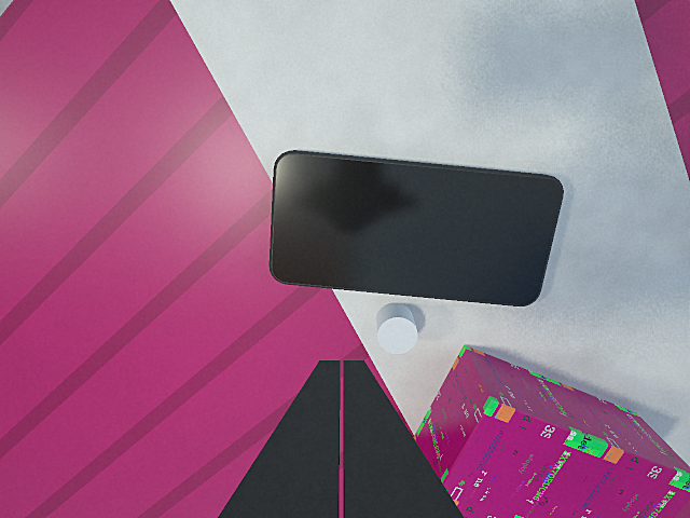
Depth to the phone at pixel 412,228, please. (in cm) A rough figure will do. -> 24 centimeters
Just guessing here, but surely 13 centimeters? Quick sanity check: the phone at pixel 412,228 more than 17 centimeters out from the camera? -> yes
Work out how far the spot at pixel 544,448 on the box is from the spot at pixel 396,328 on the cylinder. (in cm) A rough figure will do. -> 10 centimeters
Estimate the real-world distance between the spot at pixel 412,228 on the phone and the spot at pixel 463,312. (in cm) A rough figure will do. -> 6 centimeters
